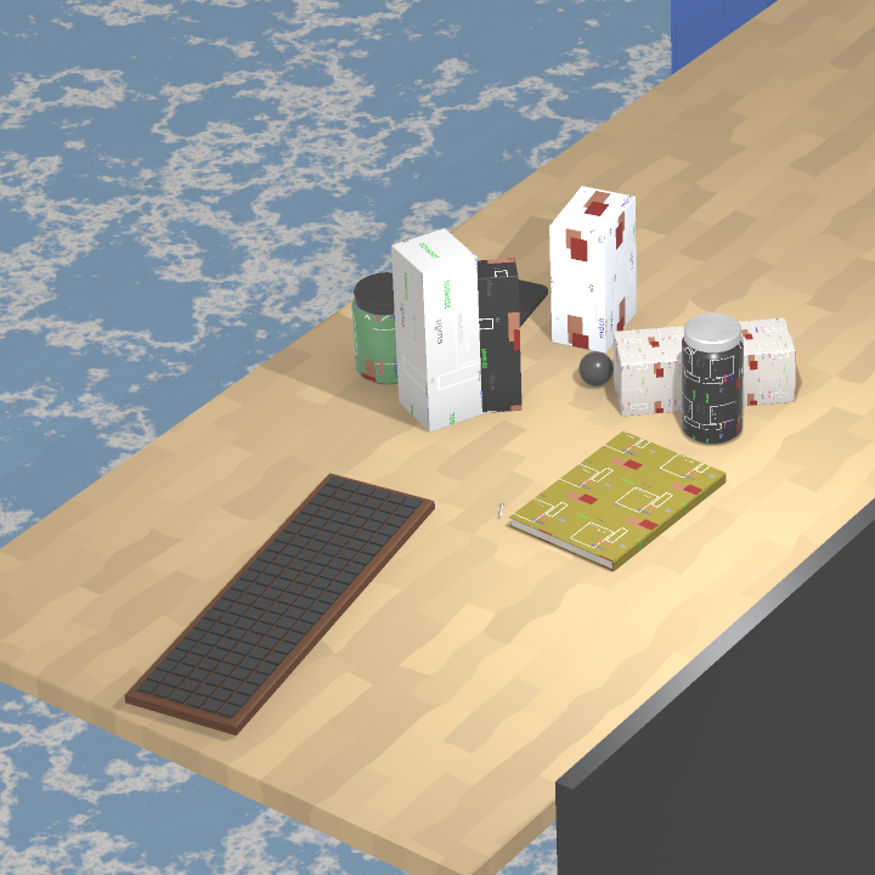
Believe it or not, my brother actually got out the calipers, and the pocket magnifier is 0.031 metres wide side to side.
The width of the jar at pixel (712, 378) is 0.07 metres.
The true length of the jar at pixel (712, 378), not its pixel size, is 0.15 metres.
